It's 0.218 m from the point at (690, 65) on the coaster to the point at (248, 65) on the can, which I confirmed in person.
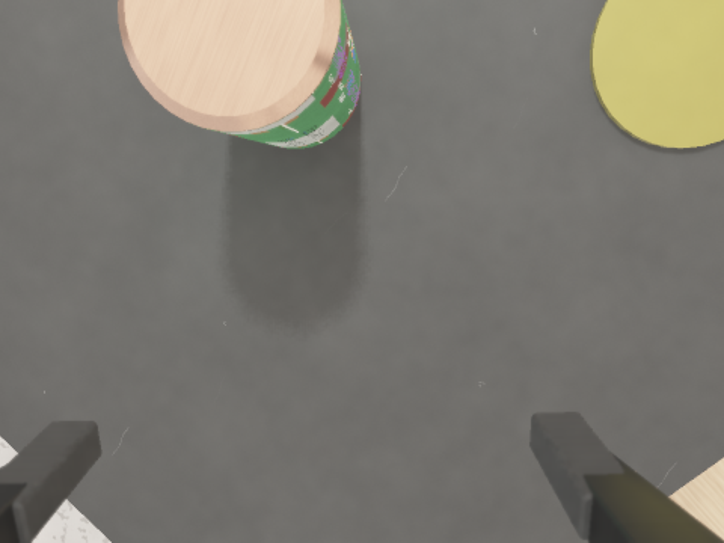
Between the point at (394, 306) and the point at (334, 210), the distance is 0.061 m.
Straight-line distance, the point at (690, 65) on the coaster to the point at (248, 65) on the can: 0.218 m.
